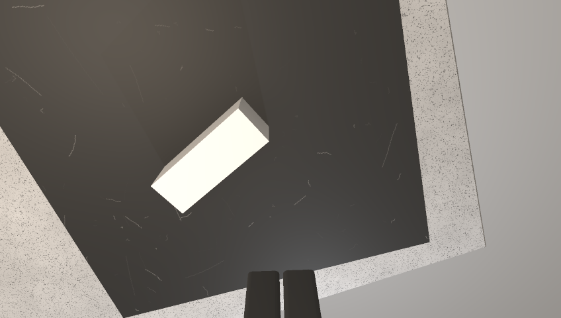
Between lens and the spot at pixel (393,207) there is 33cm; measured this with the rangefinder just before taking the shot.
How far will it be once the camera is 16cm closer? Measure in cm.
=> 17
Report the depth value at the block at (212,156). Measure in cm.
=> 26
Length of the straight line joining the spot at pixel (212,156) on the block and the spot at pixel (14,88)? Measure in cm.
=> 17.7
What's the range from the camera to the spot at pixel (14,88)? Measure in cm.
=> 27.3
